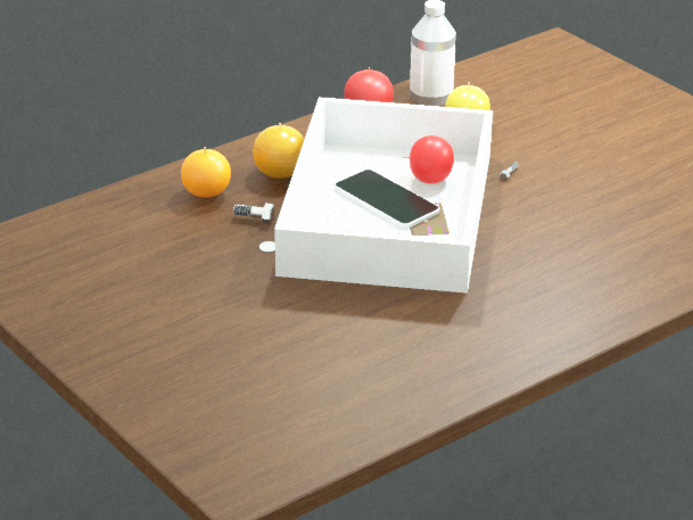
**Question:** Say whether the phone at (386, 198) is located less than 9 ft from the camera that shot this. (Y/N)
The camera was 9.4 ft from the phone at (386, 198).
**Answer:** N

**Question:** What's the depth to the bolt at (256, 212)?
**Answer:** About 9.2 ft

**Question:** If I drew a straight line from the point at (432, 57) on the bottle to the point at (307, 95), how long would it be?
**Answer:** About 6.7 ft

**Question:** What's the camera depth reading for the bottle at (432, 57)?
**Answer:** About 10.2 ft

